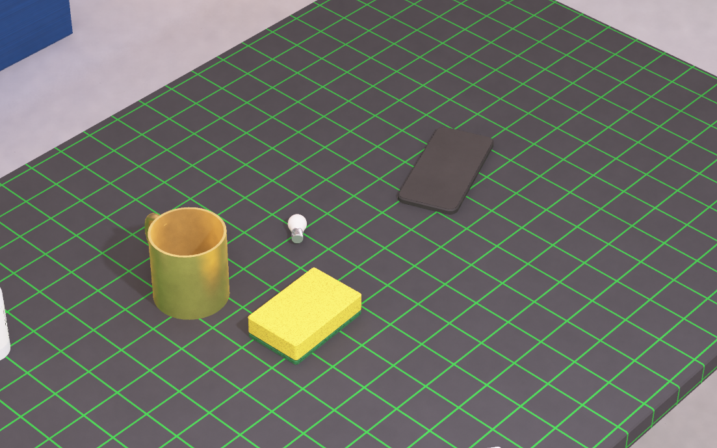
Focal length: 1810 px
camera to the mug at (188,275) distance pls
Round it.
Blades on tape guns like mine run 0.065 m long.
The range from the camera to the mug at (188,275) is 2 m.
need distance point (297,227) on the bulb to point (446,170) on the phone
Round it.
Measured point to point, point (297,227) on the bulb and point (446,170) on the phone are 0.2 m apart.
